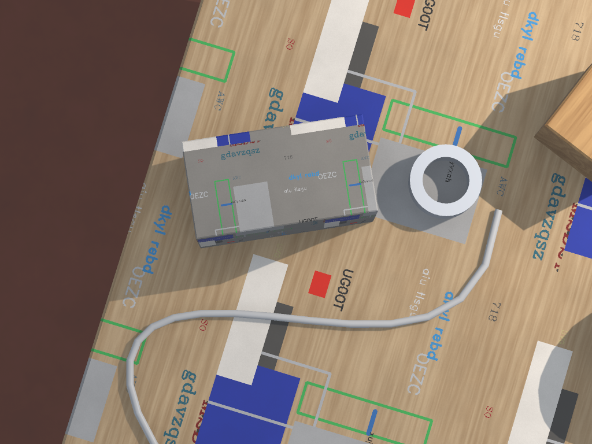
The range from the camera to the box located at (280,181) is 1.3 m.
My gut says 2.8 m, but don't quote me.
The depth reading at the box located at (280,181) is 1.3 m.
